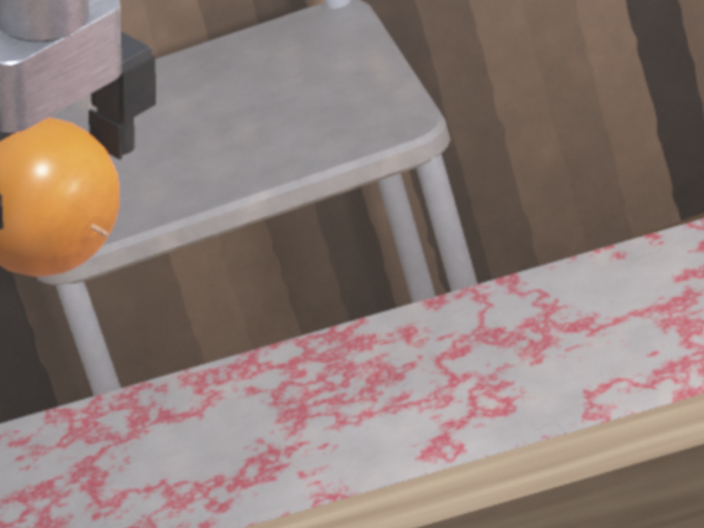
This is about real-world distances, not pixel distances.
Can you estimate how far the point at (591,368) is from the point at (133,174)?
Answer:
5.2 ft
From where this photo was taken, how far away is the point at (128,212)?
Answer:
11 ft
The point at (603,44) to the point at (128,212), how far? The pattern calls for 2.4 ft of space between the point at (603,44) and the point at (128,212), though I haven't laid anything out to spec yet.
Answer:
2.6 ft
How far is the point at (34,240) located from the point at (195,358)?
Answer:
7.7 ft
